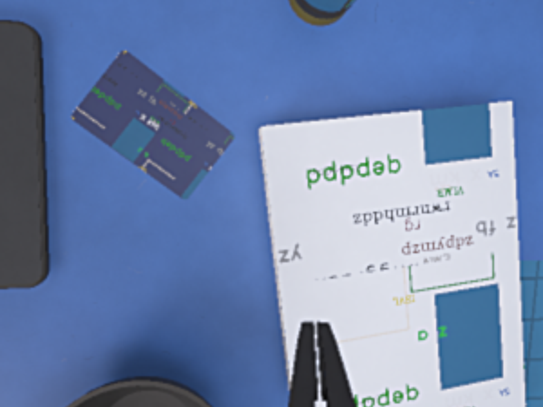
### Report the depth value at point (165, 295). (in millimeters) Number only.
282

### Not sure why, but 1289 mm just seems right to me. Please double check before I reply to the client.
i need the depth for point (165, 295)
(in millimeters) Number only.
282

